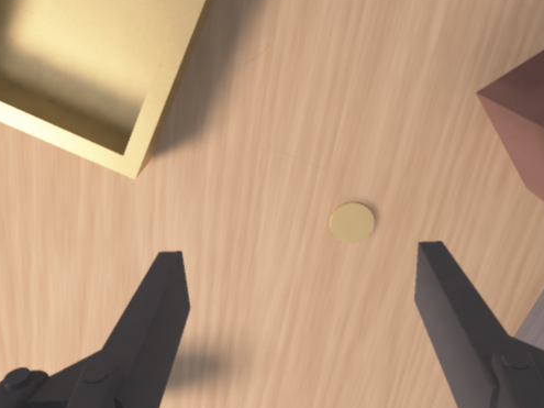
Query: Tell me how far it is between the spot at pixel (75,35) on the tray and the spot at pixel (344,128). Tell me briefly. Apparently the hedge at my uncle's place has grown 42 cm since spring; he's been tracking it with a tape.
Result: Around 12.6 cm.
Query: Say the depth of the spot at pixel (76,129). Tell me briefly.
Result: I'd estimate 21.2 cm.
